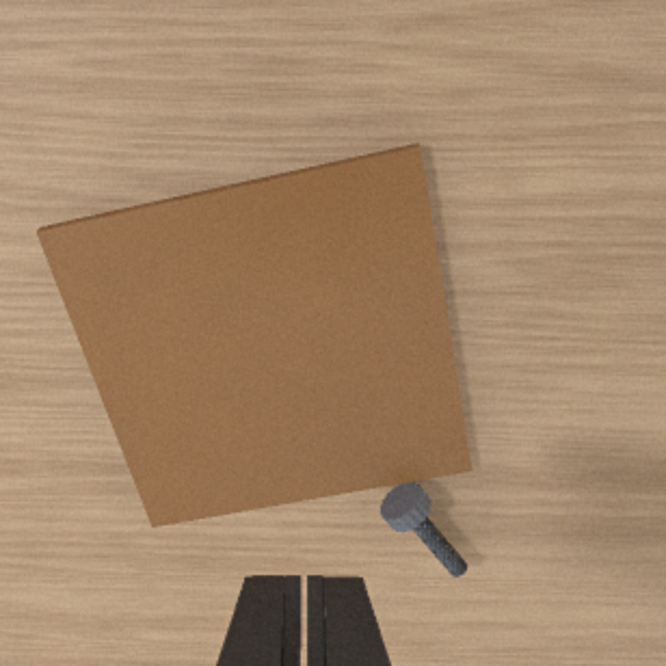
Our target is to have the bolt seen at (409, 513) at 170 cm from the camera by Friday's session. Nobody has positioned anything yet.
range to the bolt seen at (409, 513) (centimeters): 19.5
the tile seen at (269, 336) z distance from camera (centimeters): 18.2
